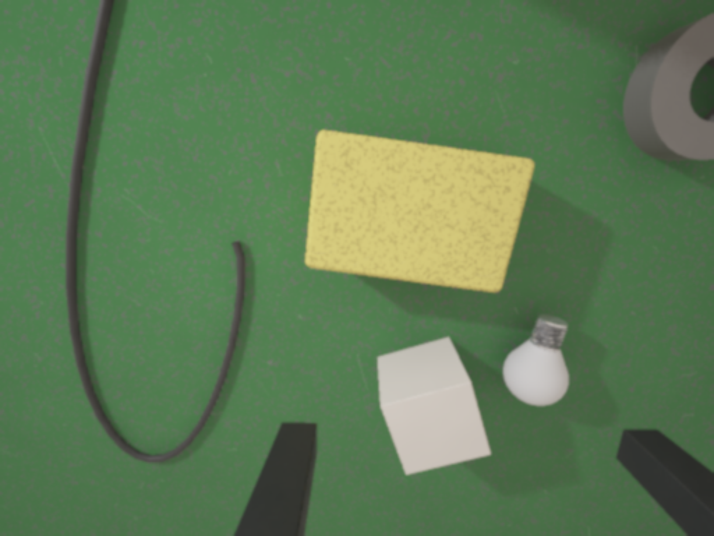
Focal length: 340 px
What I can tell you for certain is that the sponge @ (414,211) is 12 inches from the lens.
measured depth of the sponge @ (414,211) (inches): 12
